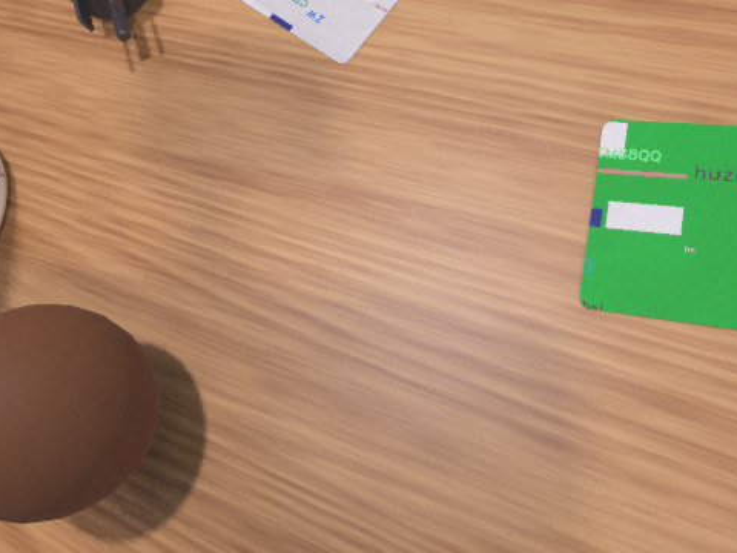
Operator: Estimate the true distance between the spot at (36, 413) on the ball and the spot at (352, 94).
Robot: 12.7 cm.
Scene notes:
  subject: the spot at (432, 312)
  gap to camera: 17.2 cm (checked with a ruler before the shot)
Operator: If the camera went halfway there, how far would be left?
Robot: 8.6 cm.
